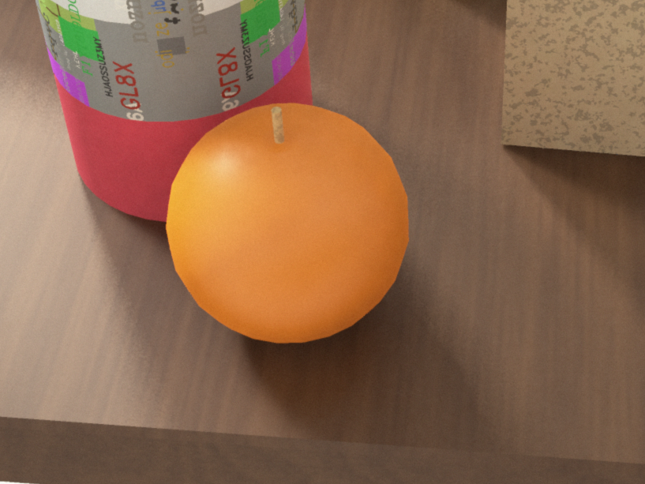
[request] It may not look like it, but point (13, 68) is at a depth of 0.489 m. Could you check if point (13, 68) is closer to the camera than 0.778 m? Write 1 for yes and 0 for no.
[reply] 1
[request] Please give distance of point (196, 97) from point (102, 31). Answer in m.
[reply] 0.032 m
